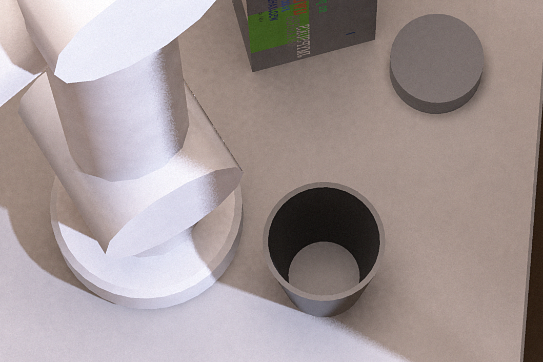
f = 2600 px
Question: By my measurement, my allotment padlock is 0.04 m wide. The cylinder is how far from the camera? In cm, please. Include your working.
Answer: Actual span ≈ 5.4 cm
Endpoints: (389, 61), (483, 66)
Apparent span = √((483 - 389)² + (66 - 61)²) = 94 px
Distance = focal length · actual span / apparent span = 2600 · 5.4 / 94 = 149.4 cm
